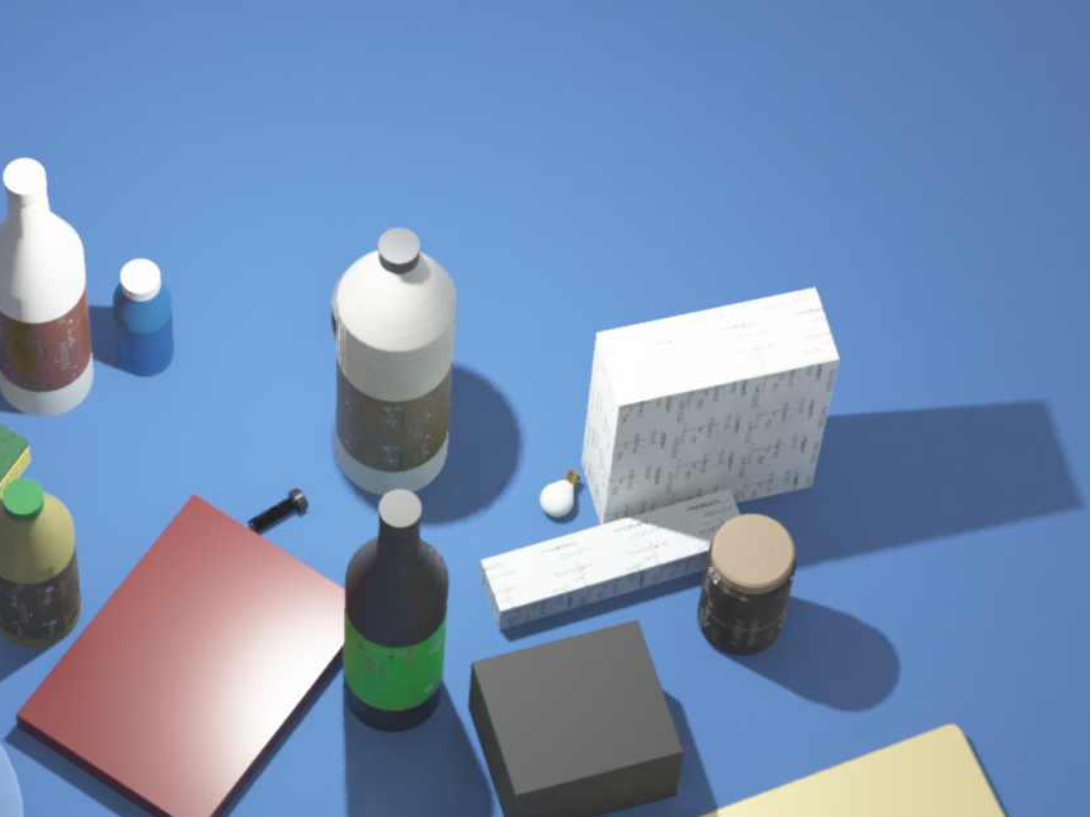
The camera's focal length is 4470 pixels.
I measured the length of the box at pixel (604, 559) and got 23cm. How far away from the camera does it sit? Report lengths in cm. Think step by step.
Actual span: about 23.0 cm, as given
Opposite edges: (486, 596), (719, 527)
Span in the image = sqrt((719 - 486)^2 + (596 - 527)^2) = 243 px
Distance from the camera = focal length * actual span / span in the image = 4470 * 23.0 / 243 = 423.1 cm
